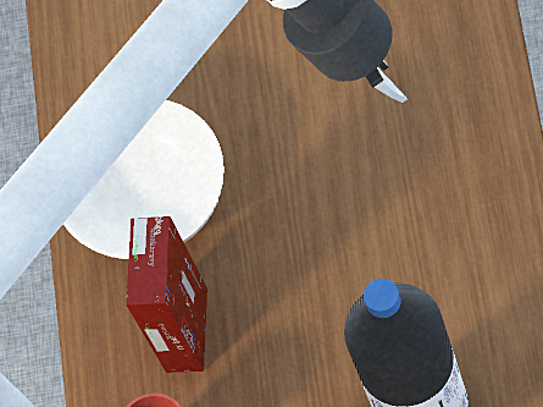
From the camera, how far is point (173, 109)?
268 centimeters.
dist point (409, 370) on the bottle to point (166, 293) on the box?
26 centimeters.
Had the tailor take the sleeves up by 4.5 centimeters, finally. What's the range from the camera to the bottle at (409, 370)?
232 centimeters.
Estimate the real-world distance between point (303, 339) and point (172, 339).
14 centimeters.
